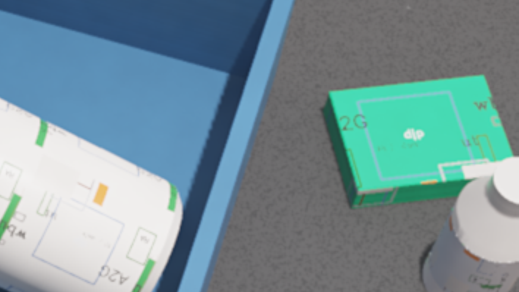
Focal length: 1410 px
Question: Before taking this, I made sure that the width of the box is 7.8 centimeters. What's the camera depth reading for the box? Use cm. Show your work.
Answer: Actual size = 7.8 cm, as given
Edge pixels: (335, 150), (504, 131)
Size in pixels = √((504 - 335)² + (150 - 131)²) = 170 px
Depth = focal length × actual size / size in pixels = 1410 × 7.8 / 170 = 64.7 cm
